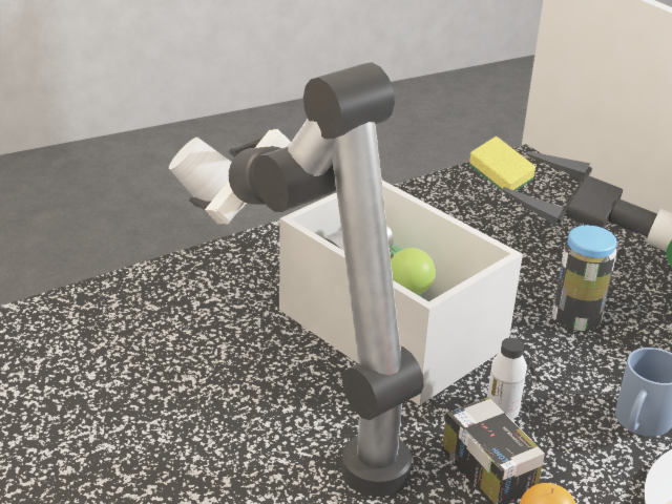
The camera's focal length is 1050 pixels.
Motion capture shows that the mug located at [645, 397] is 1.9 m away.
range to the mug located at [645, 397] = 1.9 m
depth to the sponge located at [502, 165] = 2.35 m
